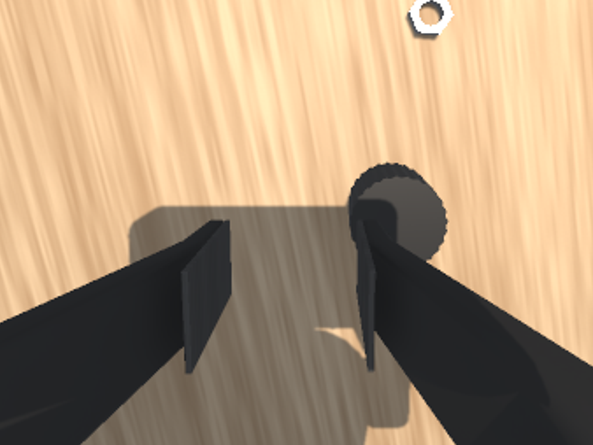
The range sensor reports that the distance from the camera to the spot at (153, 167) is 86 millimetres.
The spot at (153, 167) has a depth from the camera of 86 millimetres.
